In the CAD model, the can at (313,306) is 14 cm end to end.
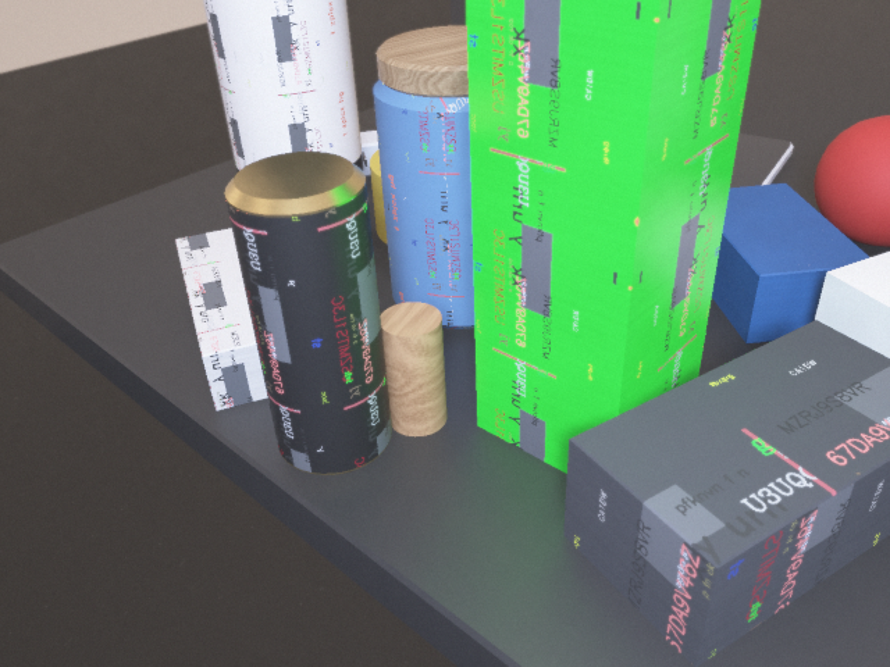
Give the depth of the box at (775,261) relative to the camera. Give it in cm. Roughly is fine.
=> 43 cm
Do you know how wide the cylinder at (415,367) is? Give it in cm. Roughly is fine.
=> 3 cm
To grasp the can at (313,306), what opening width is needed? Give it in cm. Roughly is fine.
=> 5 cm
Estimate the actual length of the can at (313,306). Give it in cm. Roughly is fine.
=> 14 cm
